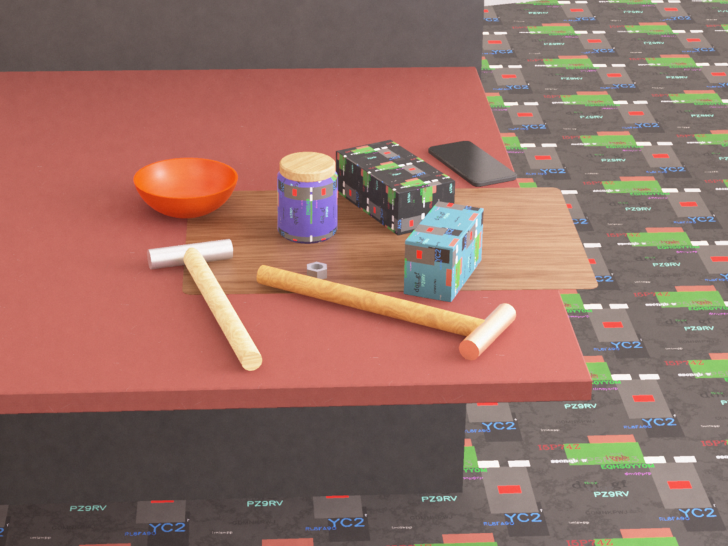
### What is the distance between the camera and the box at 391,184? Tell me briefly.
I'd say 2.4 metres.

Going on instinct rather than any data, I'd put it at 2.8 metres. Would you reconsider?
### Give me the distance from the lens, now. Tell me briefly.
Roughly 2.4 metres from the viewpoint.

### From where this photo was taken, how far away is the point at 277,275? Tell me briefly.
Roughly 2.3 metres from the viewpoint.

